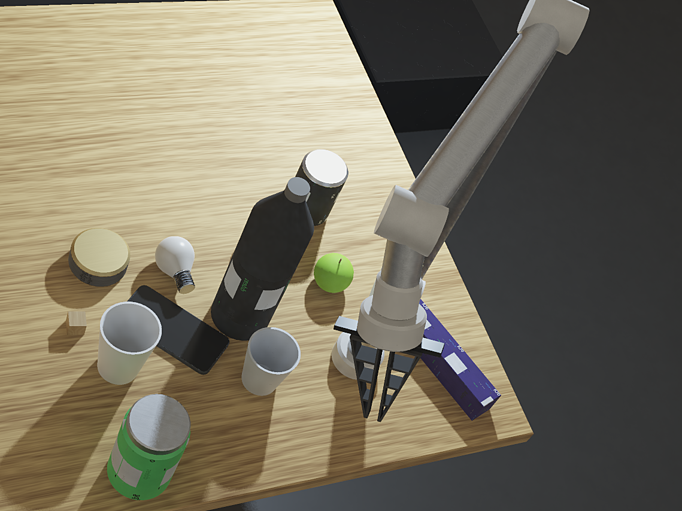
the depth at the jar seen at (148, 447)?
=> 4.9 feet
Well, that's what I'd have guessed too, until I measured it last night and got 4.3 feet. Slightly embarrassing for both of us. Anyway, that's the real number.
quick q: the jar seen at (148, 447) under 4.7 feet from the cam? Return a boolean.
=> True
